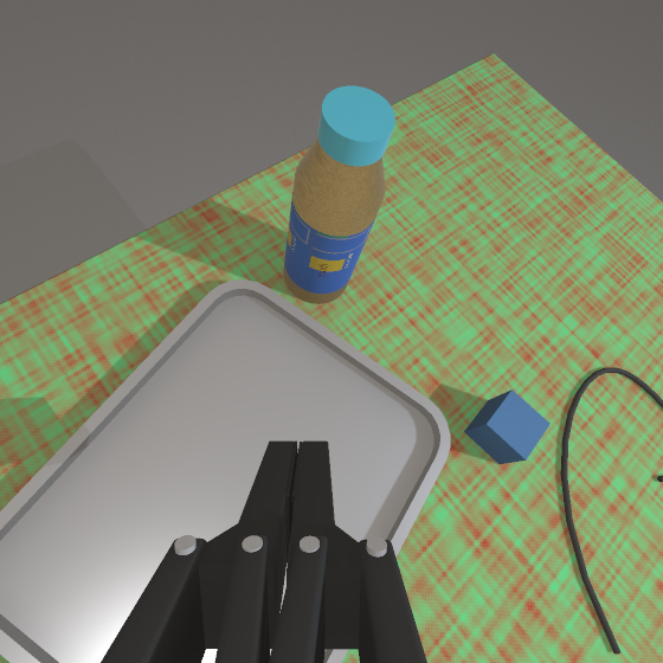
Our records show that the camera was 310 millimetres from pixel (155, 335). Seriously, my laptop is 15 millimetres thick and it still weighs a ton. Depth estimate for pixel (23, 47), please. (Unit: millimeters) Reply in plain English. The z-distance from the camera to pixel (23, 47) is 1636 millimetres.
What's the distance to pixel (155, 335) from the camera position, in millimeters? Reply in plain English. The depth of pixel (155, 335) is 310 millimetres.
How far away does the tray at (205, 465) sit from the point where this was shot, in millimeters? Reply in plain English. The tray at (205, 465) is at a depth of 279 millimetres.
